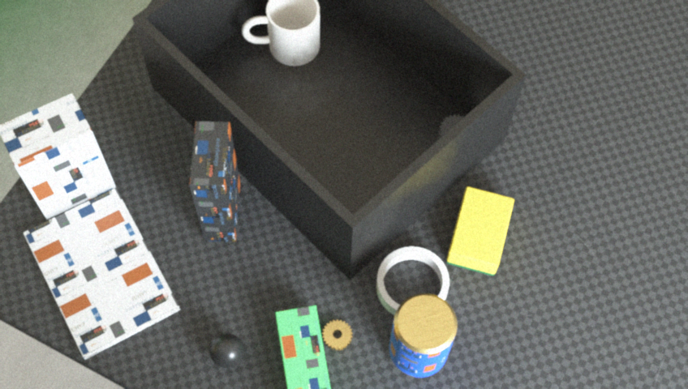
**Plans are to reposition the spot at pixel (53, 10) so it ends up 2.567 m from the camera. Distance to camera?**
2.237 m.

